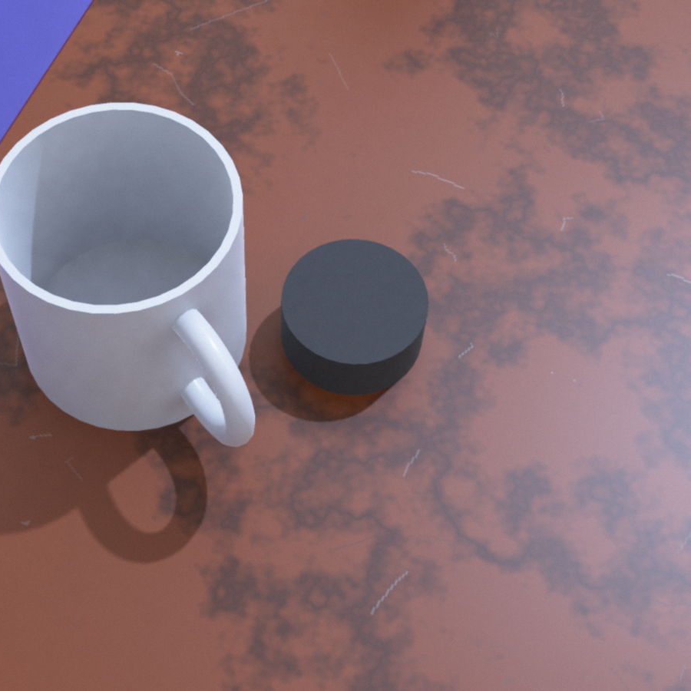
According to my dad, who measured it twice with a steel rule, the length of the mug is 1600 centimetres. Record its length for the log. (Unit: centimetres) I think there's been a mix-up: it looks like 11.7 centimetres, not 1600 centimetres.
